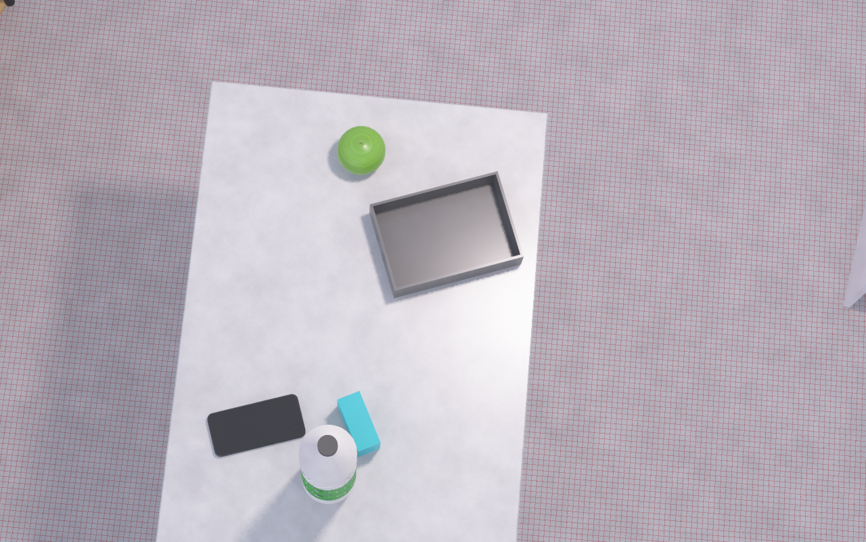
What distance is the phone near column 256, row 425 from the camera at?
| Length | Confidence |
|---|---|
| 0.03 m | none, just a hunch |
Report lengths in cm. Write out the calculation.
Physical size ≈ 15.0 cm
Endpoints: (211, 436), (301, 414)
Size in the image = √((301 - 211)² + (436 - 414)²) = 93 px
Focal length ≈ 1900 px
Depth = focal length · physical size / size in the image = 1900 · 15.0 / 93 = 306.5 cm
